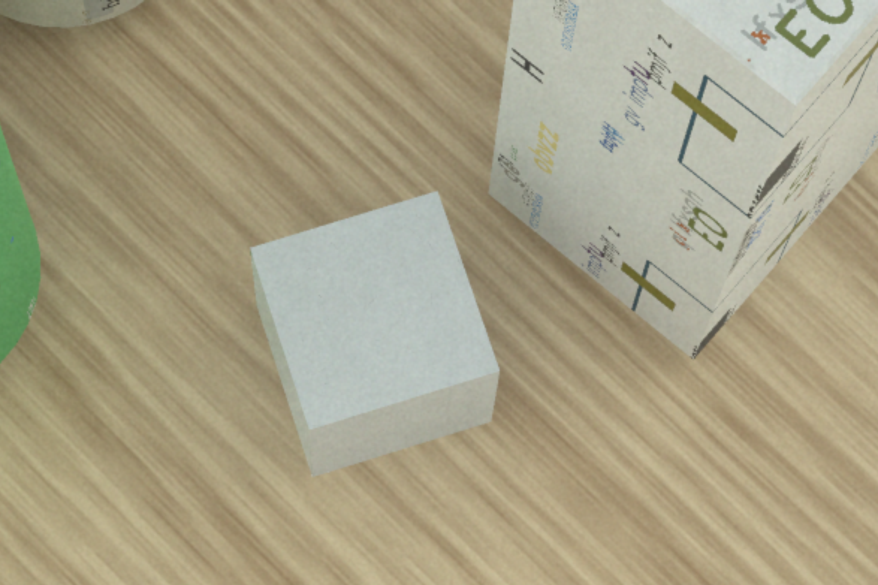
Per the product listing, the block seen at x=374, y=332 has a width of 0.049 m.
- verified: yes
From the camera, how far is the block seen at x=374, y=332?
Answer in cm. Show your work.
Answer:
Physical size = 4.9 cm (as stated)
Edge pixels: (275, 364), (475, 302)
Size in pixels = sqrt((475 - 275)**2 + (364 - 302)**2) = 209 px
Focal length ~ 2900 px
Depth = focal length * physical size / size in pixels = 2900 * 4.9 / 209 = 68.0 cm
